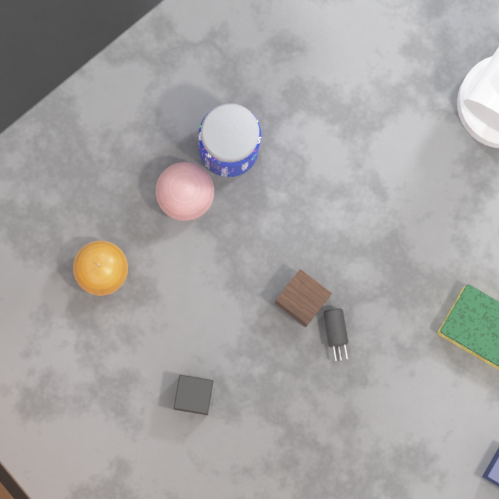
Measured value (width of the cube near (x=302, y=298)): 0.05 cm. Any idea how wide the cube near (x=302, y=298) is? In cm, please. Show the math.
0.05 cm can't be right, so I'll go by the picture.
Distance from the camera ~ 229.7 cm
Opposite edges: (286, 285), (319, 310)
Size in pixels = sqrt((319 - 286)**2 + (310 - 285)**2) = 41 px
Focal length ~ 2040 px
Actual size = distance from the camera * size in pixels / focal length = 229.7 * 41 / 2040 = 4.6 cm
